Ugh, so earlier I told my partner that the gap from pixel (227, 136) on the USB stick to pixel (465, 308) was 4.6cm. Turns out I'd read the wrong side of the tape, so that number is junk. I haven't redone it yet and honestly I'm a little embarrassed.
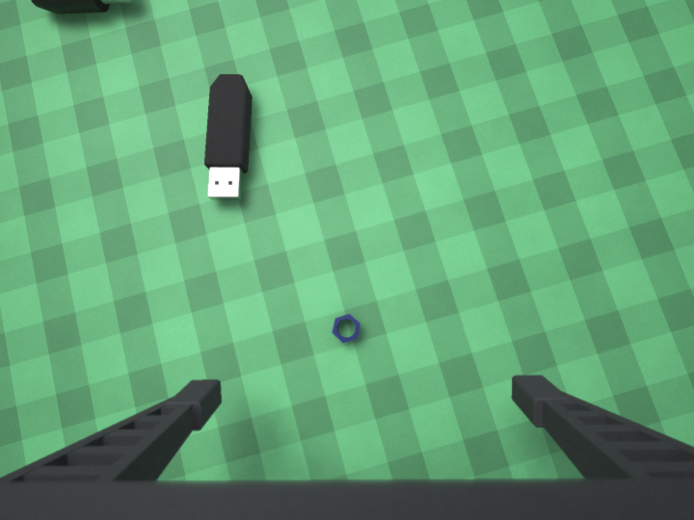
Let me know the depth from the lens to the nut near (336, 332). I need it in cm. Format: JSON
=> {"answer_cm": 16}
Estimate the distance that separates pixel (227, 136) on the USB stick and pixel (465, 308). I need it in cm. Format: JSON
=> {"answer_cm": 11.3}
